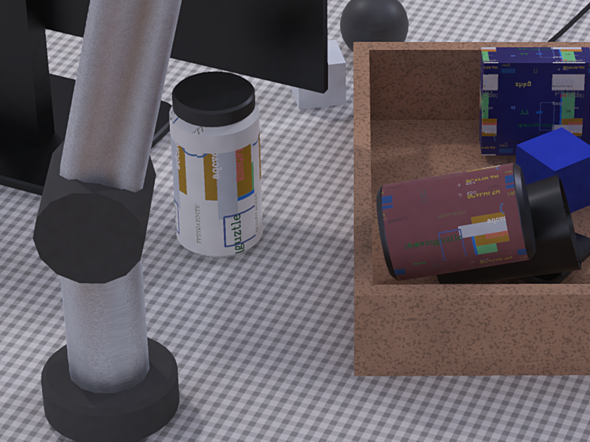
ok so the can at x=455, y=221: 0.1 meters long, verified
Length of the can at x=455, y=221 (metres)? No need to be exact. 0.1 meters.
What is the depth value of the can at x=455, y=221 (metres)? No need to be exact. 1.4 meters.
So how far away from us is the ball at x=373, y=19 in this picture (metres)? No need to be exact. 1.8 meters.
